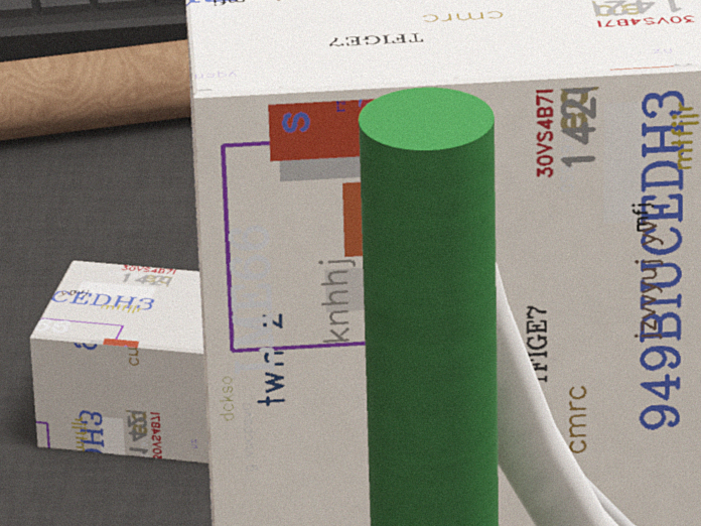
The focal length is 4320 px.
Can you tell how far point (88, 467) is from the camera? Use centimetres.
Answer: The range from the camera to point (88, 467) is 120.8 cm.
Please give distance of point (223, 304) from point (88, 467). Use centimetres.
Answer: The straight-line distance between point (223, 304) and point (88, 467) is 26.7 cm.
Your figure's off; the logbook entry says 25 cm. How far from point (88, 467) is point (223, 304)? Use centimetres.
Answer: A string stretched from point (223, 304) to point (88, 467) would measure 25 cm.
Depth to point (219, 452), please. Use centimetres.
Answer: Point (219, 452) is at a depth of 90.7 cm.
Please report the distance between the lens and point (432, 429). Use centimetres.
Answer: The depth of point (432, 429) is 55.7 cm.
